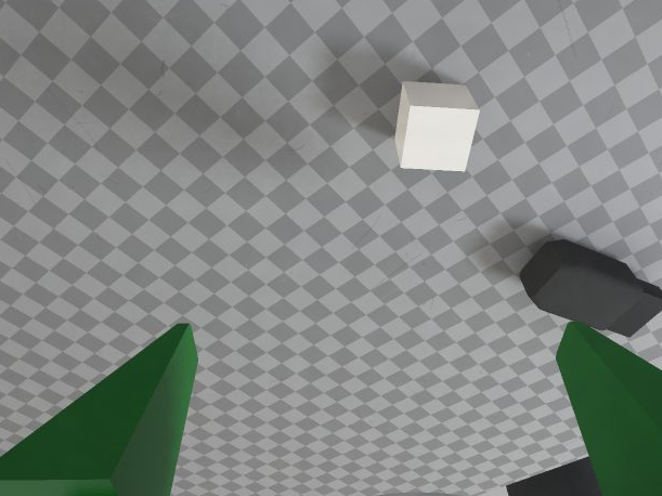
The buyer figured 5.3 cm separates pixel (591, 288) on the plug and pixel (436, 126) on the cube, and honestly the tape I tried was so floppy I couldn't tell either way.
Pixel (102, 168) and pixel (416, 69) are 10.6 cm apart.
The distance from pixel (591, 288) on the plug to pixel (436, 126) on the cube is 8.6 cm.
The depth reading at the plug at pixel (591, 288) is 16.7 cm.
